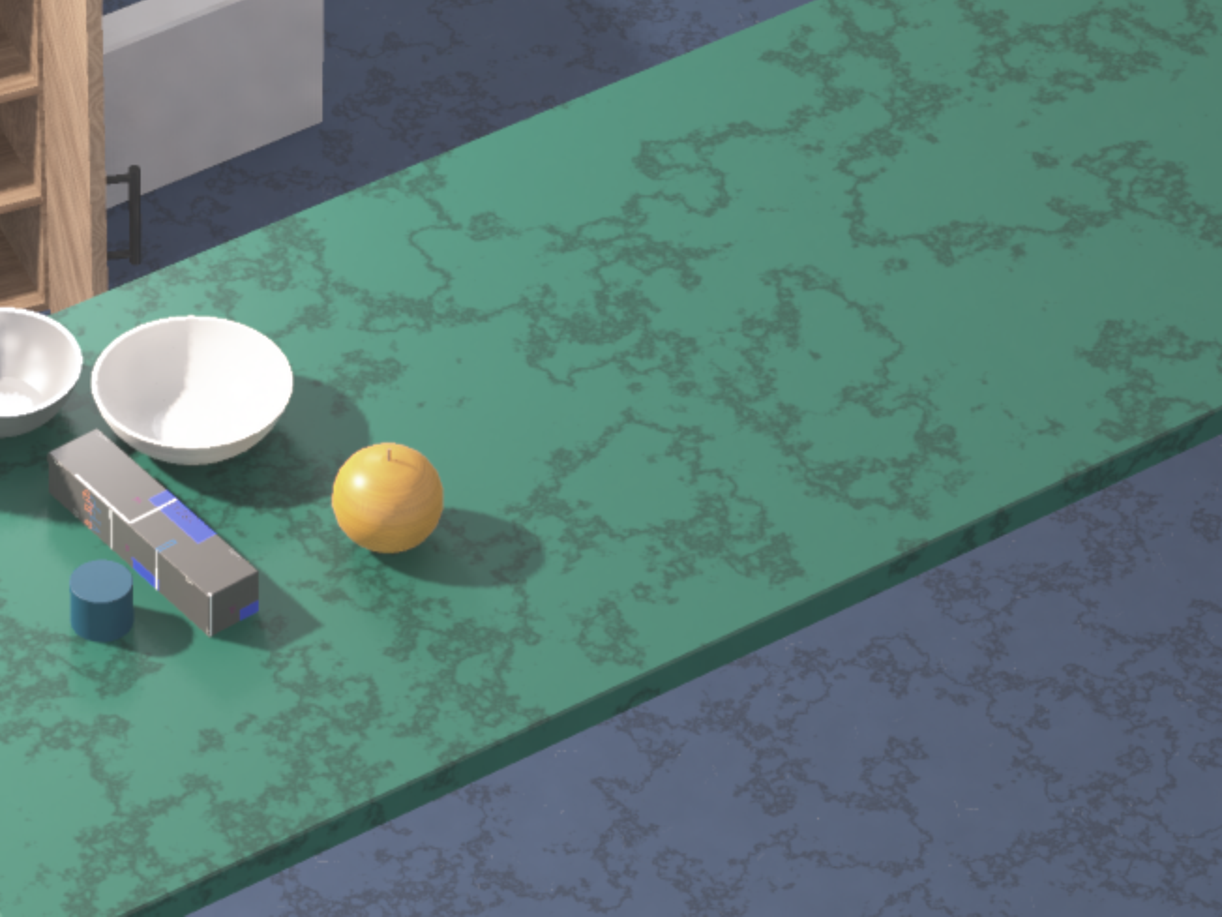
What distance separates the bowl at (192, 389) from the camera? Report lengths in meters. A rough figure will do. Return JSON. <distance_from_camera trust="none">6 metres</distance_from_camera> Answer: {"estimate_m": 4.7}
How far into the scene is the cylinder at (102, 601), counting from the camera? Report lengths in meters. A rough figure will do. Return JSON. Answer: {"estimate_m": 4.5}
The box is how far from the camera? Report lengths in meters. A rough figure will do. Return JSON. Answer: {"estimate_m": 4.6}
